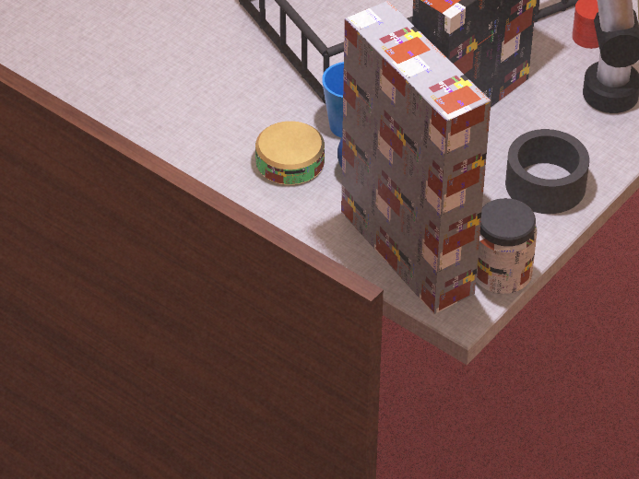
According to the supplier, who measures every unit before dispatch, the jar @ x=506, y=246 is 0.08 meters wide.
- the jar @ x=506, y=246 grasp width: 0.08 meters
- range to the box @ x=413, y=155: 2.87 meters
